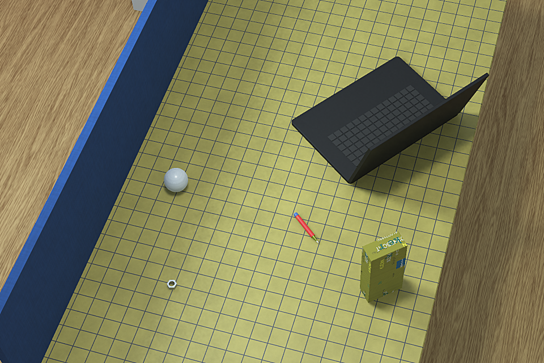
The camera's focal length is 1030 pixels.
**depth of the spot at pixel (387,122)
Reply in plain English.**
The camera is 2.51 m from the spot at pixel (387,122).

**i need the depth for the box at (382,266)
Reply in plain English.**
Around 2.14 m.

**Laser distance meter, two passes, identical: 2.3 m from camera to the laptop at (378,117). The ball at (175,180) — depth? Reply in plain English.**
The depth is 2.18 m.

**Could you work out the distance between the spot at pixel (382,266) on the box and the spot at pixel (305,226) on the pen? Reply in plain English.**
0.25 m

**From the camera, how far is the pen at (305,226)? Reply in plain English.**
2.15 m from the camera.

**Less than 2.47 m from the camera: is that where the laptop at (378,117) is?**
yes

